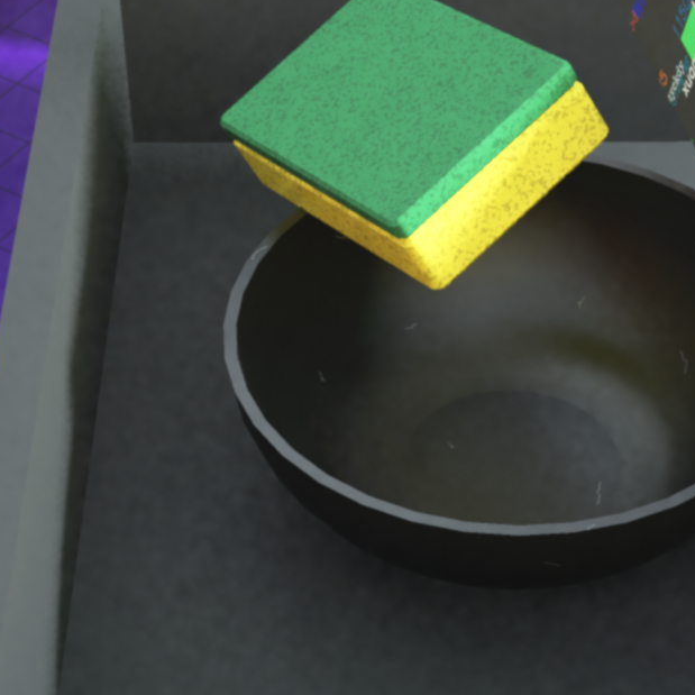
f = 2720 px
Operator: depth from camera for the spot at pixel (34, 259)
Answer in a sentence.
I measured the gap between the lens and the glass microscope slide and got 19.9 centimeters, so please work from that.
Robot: Its depth is about 64.2 centimeters.
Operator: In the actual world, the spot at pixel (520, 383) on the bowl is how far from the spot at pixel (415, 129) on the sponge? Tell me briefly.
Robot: Straight line: 9 centimeters.
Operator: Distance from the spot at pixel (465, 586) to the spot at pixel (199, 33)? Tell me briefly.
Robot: 19.5 centimeters or so.
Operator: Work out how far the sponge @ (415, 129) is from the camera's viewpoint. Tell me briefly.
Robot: About 64.7 centimeters.
